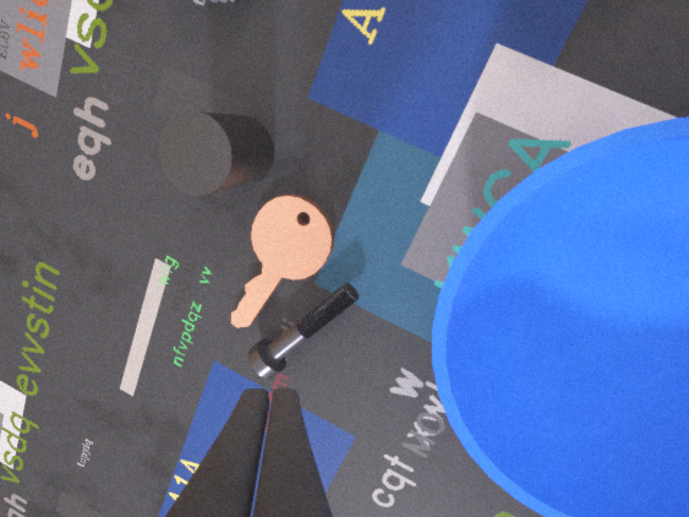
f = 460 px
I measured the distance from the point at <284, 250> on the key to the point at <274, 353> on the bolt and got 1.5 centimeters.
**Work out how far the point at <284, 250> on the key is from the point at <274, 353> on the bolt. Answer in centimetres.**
1.5

